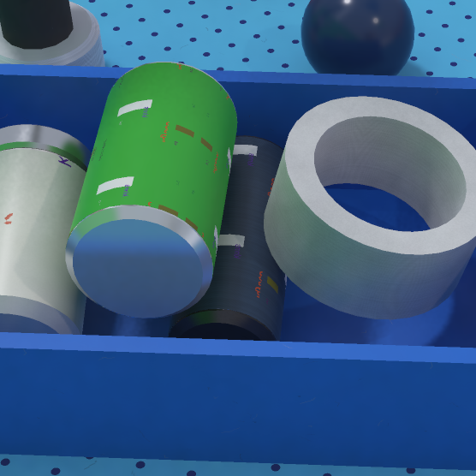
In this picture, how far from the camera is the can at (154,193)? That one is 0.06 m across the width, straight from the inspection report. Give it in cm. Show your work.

Physical size = 6.0 cm (from the question)
Edges: (87, 172), (224, 207)
Size in the image = sqrt((224 - 87)**2 + (207 - 172)**2) = 141 px
Focal length ~ 1510 px
Distance from the camera = focal length * physical size / size in the image = 1510 * 6.0 / 141 = 64.3 cm
